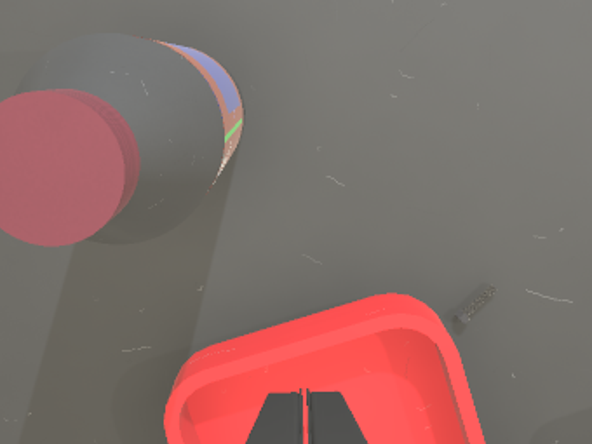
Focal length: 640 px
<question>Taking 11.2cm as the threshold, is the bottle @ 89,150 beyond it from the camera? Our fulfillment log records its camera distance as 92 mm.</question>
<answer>No.</answer>
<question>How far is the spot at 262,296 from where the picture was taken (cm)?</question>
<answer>The depth of the spot at 262,296 is 22.5cm.</answer>
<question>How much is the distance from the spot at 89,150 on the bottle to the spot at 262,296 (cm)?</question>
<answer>Between the spot at 89,150 on the bottle and the spot at 262,296, the distance is 13.9cm.</answer>
